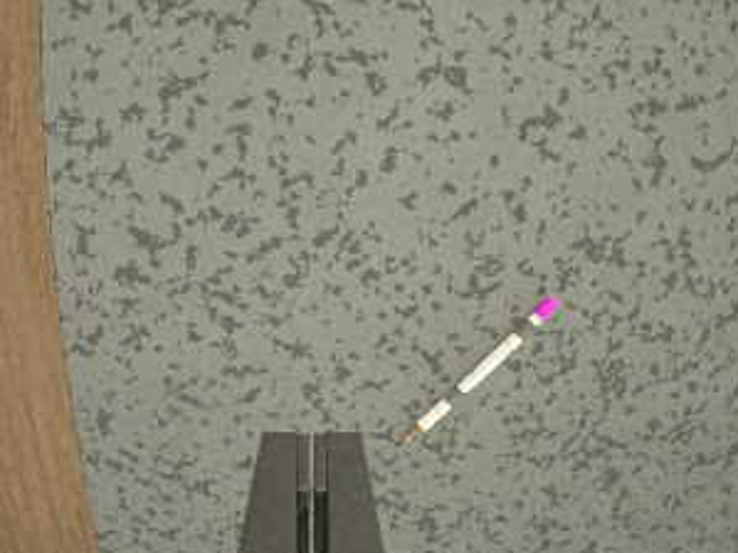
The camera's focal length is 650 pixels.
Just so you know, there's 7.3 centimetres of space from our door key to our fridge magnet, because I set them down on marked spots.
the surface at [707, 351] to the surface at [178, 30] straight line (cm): 35.8
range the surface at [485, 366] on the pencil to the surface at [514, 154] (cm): 11.8
